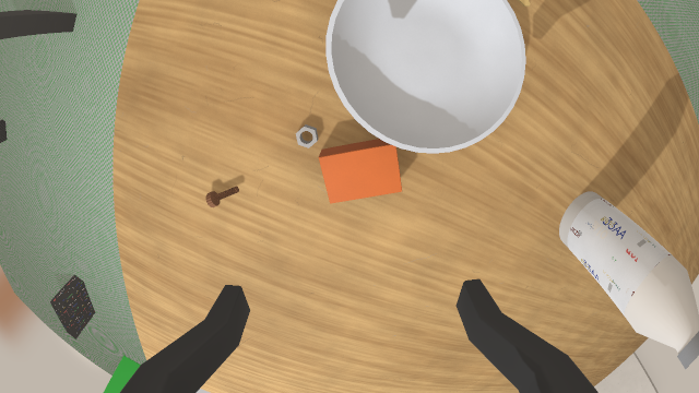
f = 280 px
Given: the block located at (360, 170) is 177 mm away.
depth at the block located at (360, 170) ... 177 mm
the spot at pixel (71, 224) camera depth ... 1181 mm
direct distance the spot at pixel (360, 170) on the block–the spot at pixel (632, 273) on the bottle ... 219 mm
